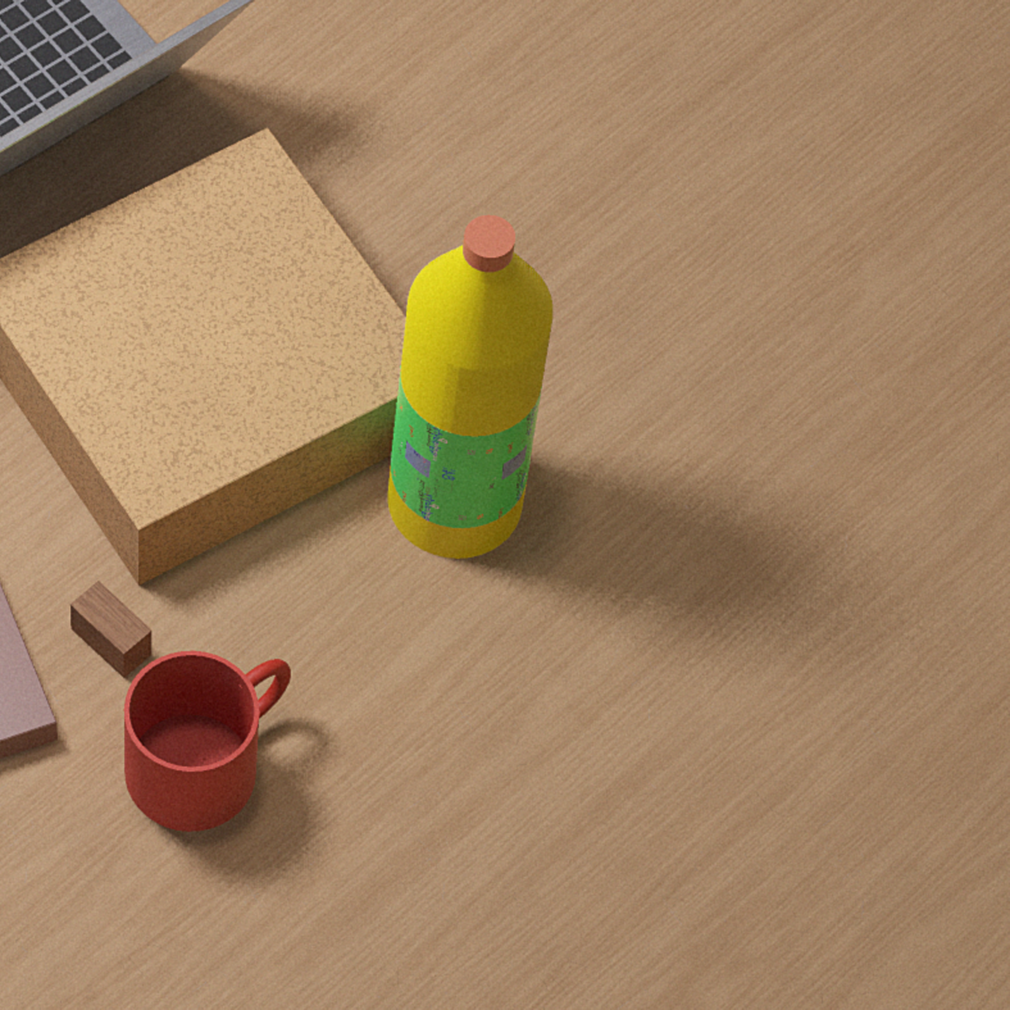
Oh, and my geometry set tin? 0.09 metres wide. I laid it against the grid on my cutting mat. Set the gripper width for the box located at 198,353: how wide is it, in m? Approximately 0.24 metres
